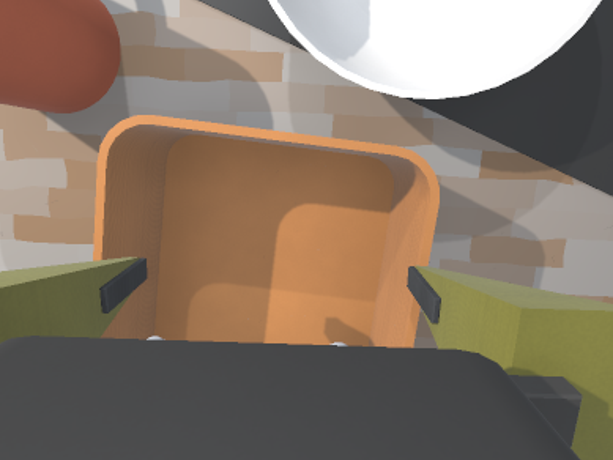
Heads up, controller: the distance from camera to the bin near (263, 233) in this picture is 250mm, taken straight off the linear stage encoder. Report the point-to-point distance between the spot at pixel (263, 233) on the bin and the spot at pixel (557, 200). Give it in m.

~0.212 m

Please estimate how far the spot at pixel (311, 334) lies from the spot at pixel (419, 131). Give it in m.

~0.169 m

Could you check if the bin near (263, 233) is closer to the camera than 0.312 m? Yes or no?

Yes

